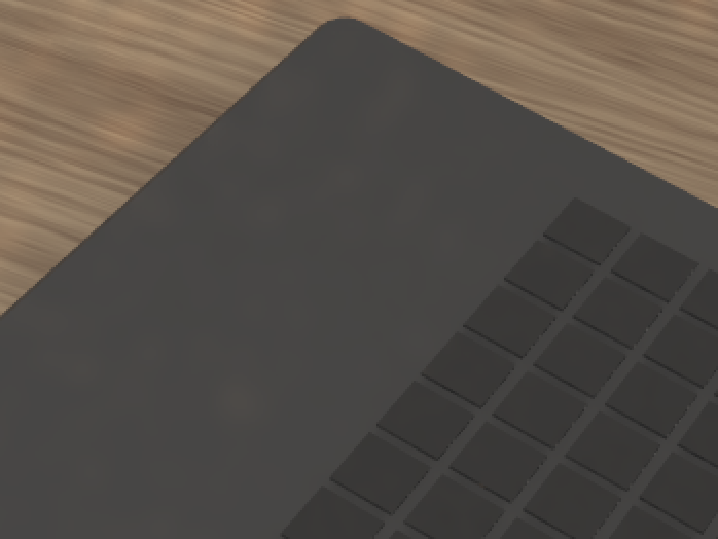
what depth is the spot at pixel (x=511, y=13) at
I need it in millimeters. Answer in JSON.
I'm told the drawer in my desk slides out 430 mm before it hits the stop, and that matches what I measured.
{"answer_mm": 640}

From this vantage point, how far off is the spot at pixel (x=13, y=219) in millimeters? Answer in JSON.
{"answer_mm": 563}

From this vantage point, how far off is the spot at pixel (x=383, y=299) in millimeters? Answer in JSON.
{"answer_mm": 544}

